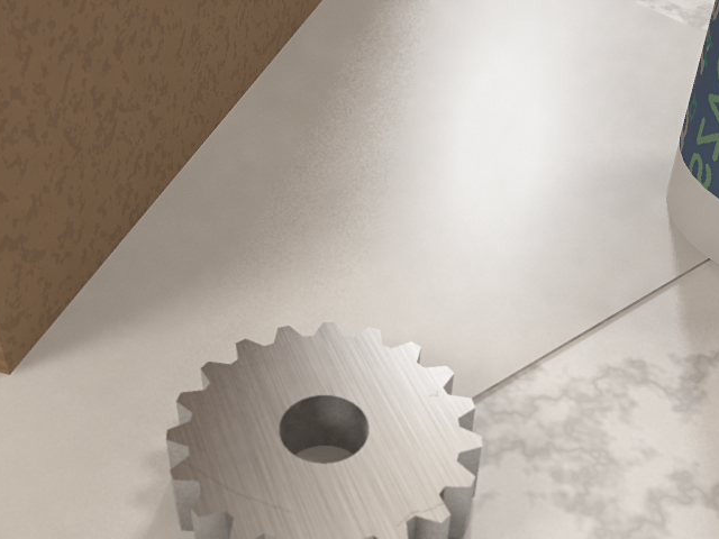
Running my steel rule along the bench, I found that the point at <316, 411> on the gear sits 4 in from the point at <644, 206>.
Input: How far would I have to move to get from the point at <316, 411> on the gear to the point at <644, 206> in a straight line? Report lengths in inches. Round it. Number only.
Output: 4
